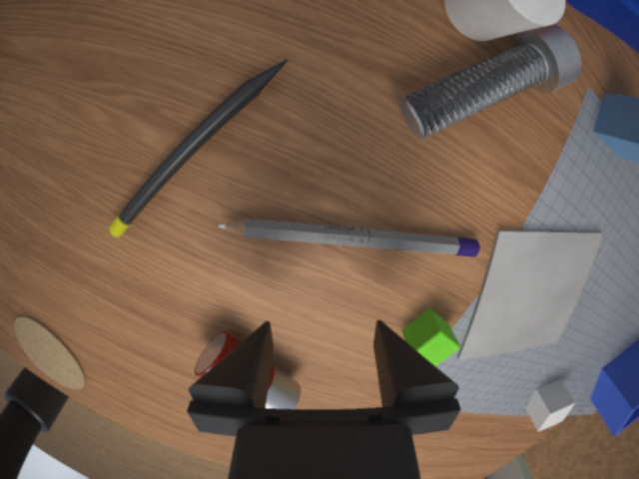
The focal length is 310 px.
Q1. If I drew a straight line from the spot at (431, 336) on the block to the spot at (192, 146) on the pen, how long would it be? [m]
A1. 0.154 m

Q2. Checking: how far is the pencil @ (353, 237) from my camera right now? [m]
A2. 0.142 m

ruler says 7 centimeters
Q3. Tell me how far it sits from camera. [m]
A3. 0.07 m

